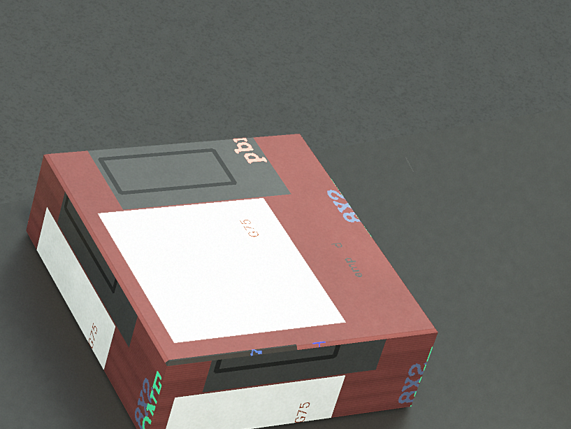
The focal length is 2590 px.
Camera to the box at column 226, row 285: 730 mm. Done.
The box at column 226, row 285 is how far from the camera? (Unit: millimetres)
730

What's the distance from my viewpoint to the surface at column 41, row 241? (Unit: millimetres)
766

